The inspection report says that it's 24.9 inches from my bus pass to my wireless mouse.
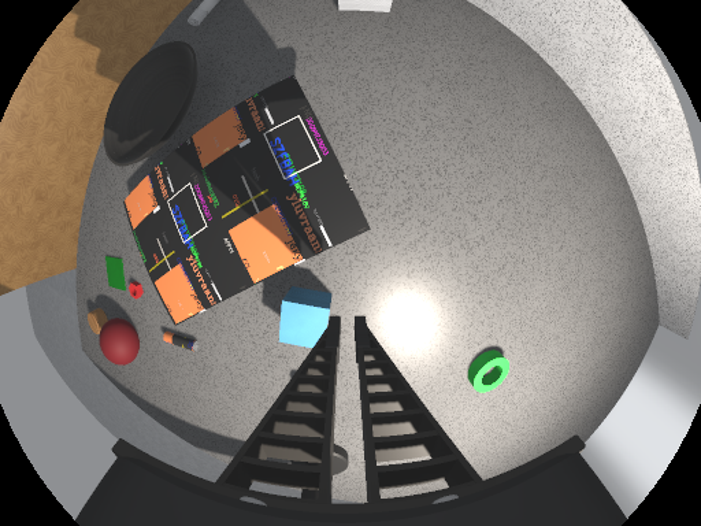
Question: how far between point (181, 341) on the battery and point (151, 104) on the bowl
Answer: 11.8 inches

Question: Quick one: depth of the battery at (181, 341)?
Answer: 8.7 inches

